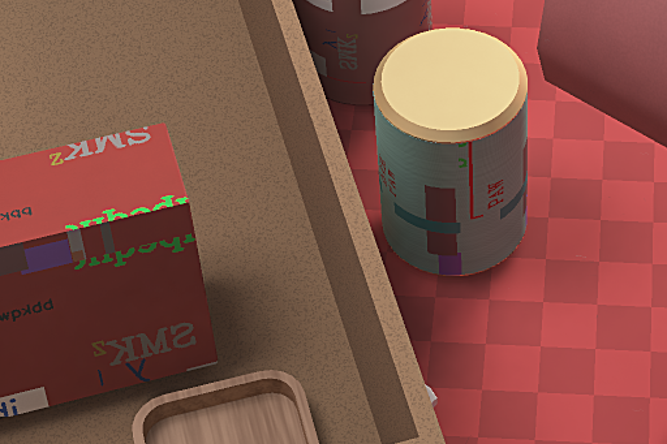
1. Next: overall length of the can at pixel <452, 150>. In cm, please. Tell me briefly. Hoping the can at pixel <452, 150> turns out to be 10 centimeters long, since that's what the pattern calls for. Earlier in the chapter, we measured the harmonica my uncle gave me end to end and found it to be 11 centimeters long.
About 12.5 centimeters.
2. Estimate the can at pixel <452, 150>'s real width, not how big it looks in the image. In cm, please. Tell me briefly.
Maybe 7.2 centimeters.
